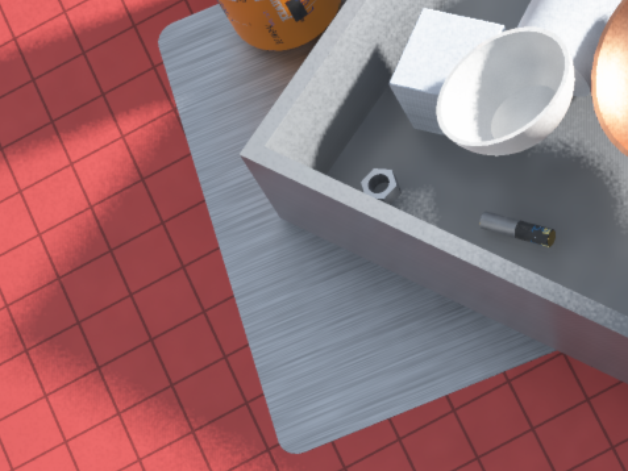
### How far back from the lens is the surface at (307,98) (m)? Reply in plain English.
Approximately 2.57 meters.

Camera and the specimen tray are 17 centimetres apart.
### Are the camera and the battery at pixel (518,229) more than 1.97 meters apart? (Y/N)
Y.

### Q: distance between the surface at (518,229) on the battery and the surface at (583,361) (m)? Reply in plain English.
The distance is about 0.09 meters.

